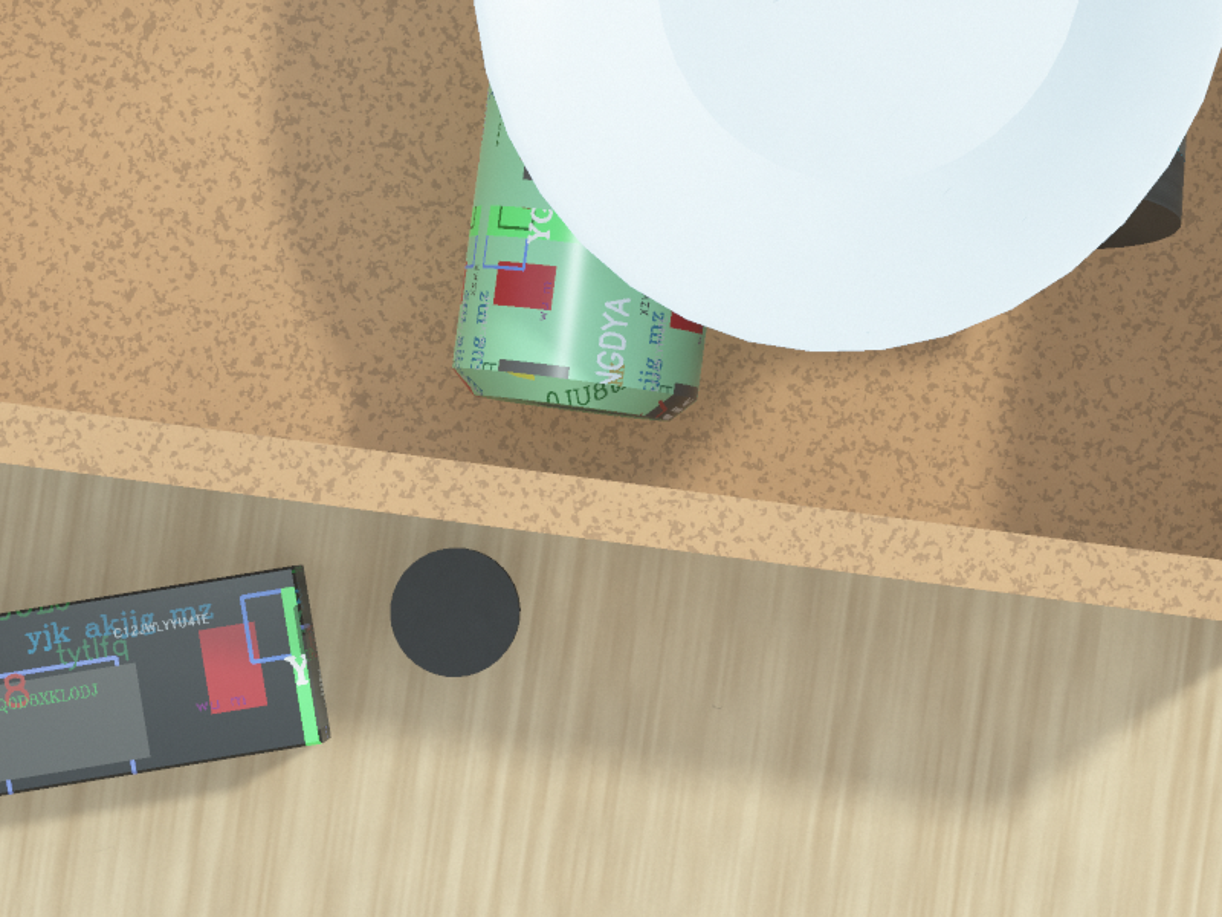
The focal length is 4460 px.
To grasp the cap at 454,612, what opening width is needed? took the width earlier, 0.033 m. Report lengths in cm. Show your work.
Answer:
Actual size = 3.3 cm (from the question)
So the width is 3.3 cm.
